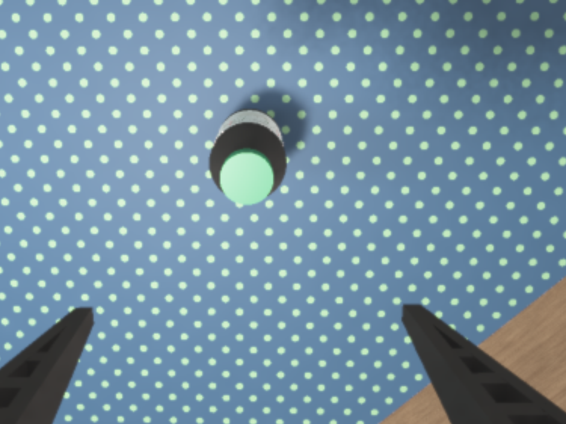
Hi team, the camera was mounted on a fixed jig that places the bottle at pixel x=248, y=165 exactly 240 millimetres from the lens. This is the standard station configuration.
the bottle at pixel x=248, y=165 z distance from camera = 240 millimetres.
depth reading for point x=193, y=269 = 362 millimetres.
